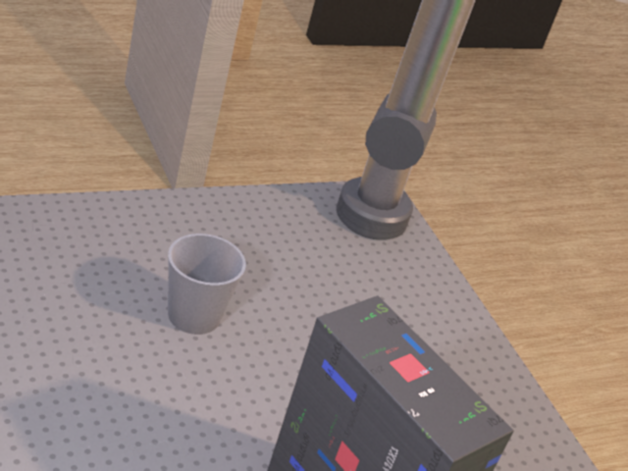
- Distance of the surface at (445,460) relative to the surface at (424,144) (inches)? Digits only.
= 21.2
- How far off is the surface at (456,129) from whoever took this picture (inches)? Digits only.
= 128
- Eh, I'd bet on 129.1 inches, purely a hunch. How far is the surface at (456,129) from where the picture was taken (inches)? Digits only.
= 128
